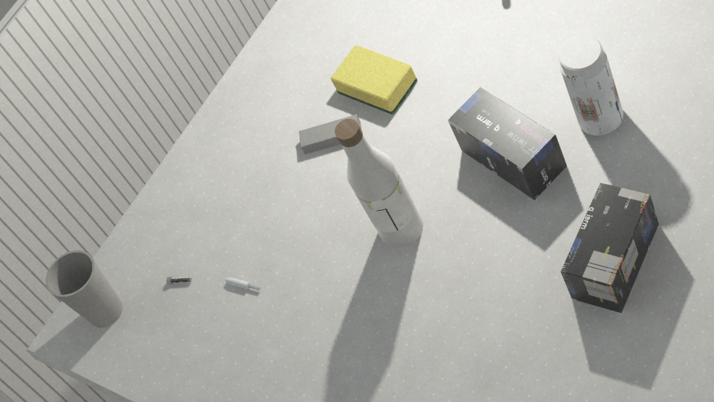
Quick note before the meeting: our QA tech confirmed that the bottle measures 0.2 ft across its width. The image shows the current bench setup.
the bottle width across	0.2 ft.
